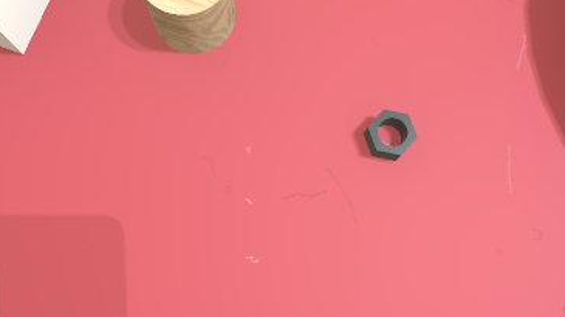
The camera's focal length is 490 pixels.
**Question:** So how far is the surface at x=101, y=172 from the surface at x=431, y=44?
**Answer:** About 110 mm

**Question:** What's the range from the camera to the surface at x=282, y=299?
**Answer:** About 138 mm

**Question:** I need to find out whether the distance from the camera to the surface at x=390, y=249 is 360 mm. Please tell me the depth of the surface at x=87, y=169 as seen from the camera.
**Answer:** About 145 mm

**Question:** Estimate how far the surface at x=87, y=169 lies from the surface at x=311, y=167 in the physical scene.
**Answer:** About 67 mm

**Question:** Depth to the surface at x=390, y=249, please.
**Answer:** About 143 mm

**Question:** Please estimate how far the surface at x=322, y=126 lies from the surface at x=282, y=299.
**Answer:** About 54 mm

